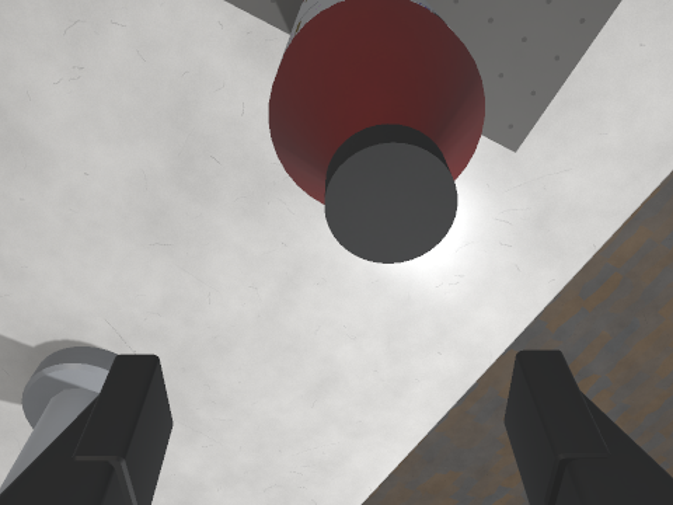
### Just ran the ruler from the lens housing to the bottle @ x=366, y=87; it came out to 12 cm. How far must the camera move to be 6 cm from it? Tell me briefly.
Going by the figure you gave, it's 6 cm.

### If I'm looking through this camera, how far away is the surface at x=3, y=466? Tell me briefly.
The camera is 36.2 cm from the surface at x=3, y=466.

